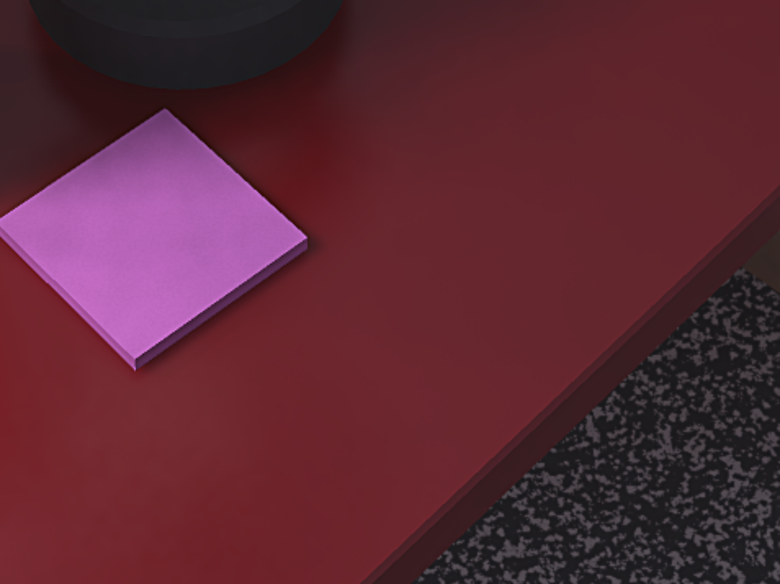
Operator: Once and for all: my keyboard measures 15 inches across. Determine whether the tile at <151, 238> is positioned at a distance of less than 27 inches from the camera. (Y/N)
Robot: N
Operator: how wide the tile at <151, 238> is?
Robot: approximately 3 inches
